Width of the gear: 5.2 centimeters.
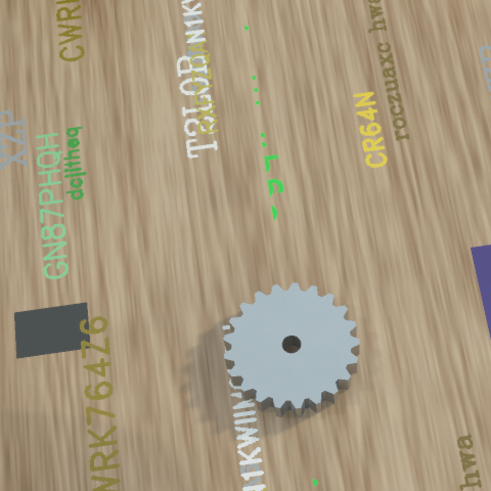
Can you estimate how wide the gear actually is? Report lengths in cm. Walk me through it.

Actual size ≈ 5.2 cm, as given
No estimate is needed, so the answer is 5.2 cm.
